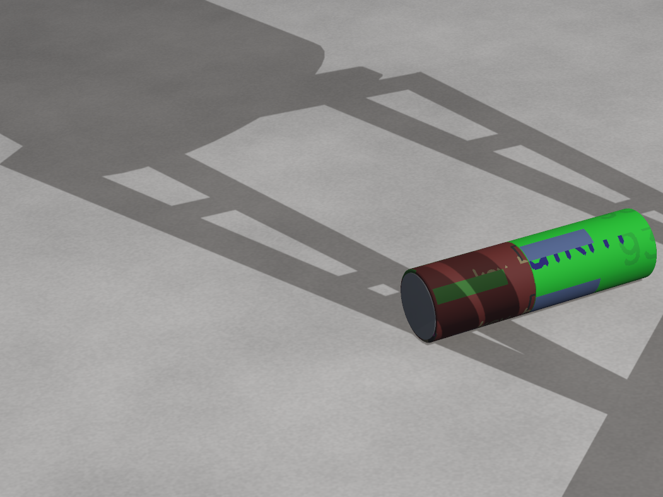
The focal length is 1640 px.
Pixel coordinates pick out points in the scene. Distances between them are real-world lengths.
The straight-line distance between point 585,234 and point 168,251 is 9 cm.
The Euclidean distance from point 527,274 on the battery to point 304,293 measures 5 cm.
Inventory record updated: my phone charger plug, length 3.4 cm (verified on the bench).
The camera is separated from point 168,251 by 35 cm.
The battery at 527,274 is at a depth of 31 cm.
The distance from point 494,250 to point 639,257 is 3 cm.
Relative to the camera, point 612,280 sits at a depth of 32 cm.
